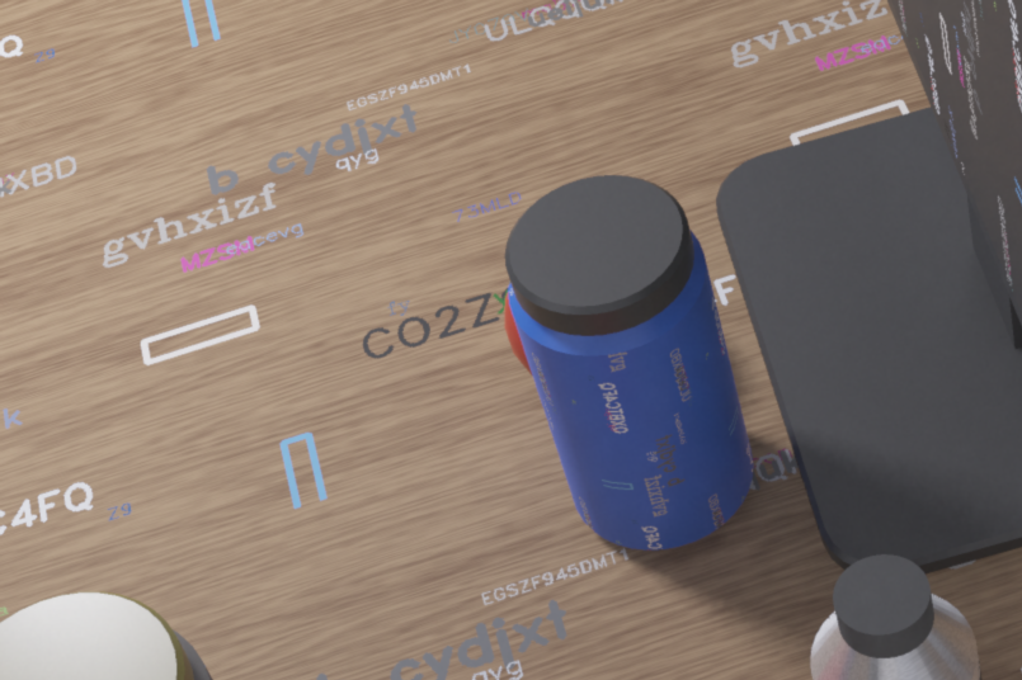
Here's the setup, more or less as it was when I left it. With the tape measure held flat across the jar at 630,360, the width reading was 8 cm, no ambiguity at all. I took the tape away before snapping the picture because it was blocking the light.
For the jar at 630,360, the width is 8 cm.
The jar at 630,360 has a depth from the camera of 108 cm.
